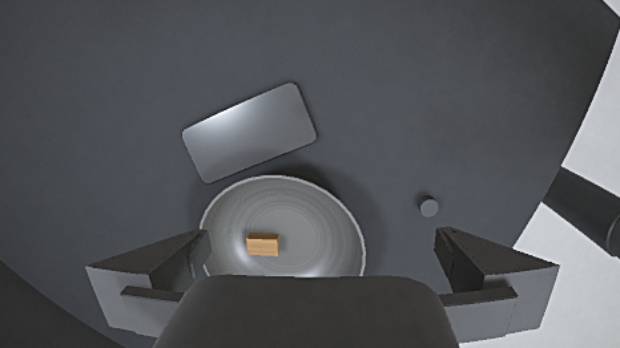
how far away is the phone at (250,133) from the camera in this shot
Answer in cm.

38.6

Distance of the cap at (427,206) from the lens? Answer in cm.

38.7

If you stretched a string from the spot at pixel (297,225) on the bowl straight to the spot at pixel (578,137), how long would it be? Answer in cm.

117.1

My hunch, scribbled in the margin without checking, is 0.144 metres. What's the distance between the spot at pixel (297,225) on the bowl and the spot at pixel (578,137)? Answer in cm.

117.1

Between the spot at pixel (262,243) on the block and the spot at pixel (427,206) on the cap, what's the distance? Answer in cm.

20.2

